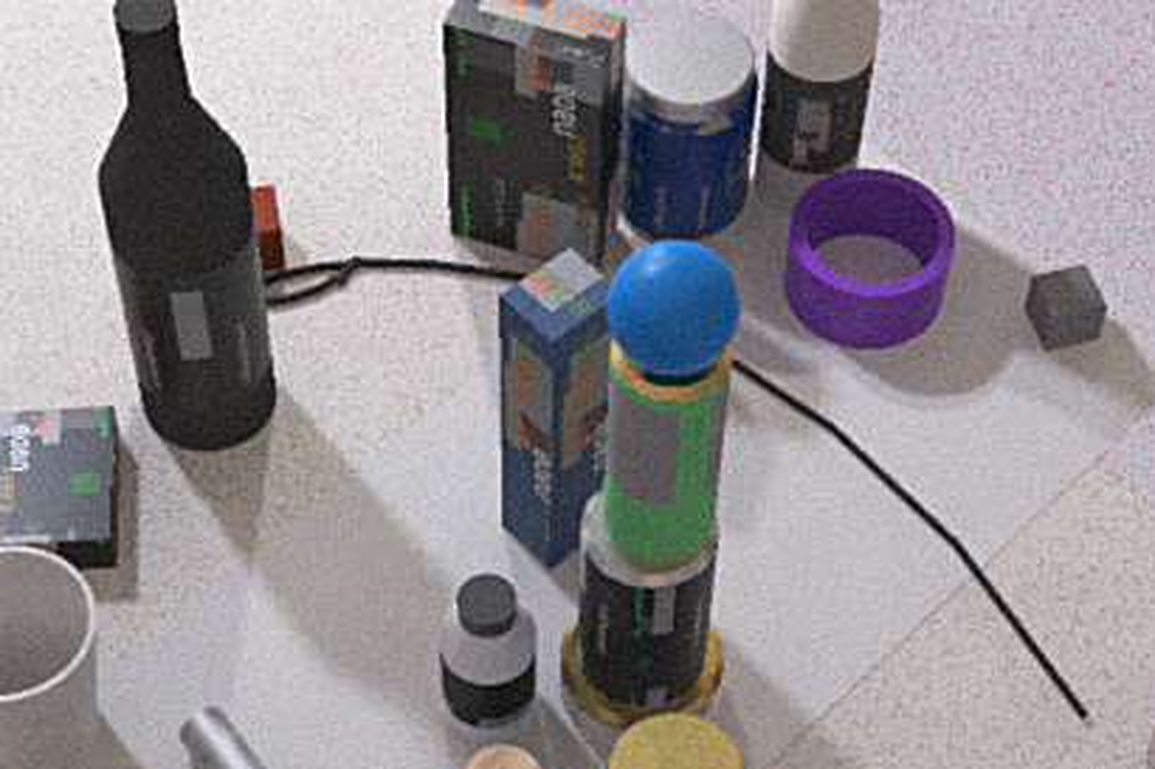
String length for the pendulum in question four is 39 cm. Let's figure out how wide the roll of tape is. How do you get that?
Depth ~ 149.7 cm
Edges: (786, 248), (948, 268)
Size in pixels = sqrt((948 - 786)**2 + (268 - 248)**2) = 163 px
Focal length ~ 2680 px
Actual size = depth * size in pixels / focal length = 149.7 * 163 / 2680 = 9.1 cm
